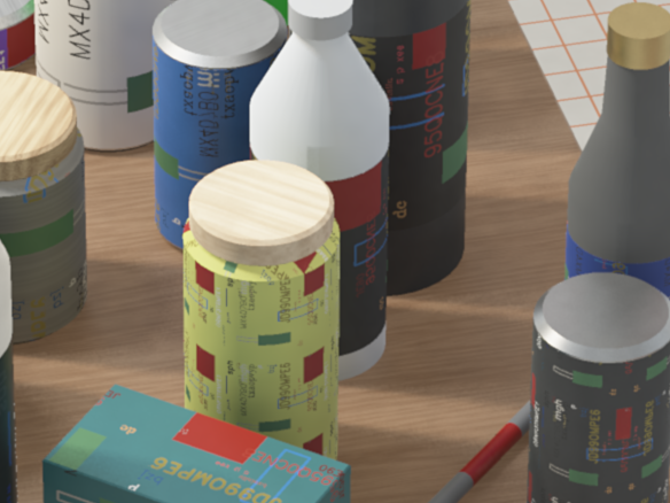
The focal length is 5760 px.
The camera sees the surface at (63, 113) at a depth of 277cm.
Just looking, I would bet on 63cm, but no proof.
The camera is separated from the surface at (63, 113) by 277cm.
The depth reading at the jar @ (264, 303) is 264cm.
